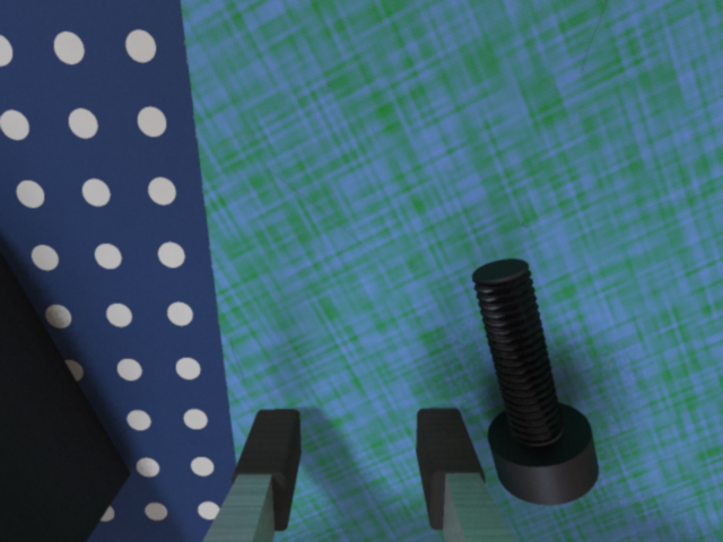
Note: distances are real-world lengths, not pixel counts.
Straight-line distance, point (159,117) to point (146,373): 6.1 cm.
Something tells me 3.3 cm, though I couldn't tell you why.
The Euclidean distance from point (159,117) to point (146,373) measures 6.1 cm.
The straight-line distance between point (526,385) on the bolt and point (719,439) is 6.6 cm.
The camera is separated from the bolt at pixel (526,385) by 10 cm.
